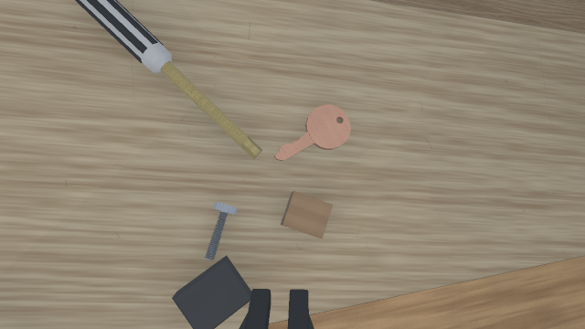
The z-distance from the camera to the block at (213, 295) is 15.7 cm.
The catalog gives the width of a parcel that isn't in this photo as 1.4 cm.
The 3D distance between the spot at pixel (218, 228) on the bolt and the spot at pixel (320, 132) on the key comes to 7.5 cm.
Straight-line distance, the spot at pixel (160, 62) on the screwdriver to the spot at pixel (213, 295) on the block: 11.7 cm.
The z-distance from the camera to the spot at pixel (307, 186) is 18.7 cm.
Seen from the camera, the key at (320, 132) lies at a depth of 18.9 cm.
